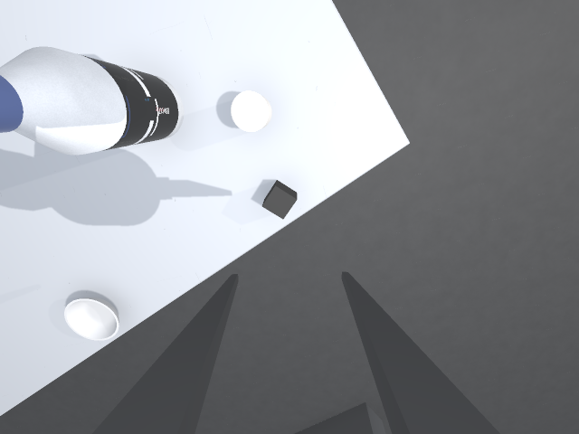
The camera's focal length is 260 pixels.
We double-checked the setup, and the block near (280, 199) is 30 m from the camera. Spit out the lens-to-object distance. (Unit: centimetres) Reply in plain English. That 30 m doesn't fit this picture. I'd estimate 29.6 cm.
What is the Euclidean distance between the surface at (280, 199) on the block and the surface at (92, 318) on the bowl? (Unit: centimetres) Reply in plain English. Straight line: 34.6 cm.
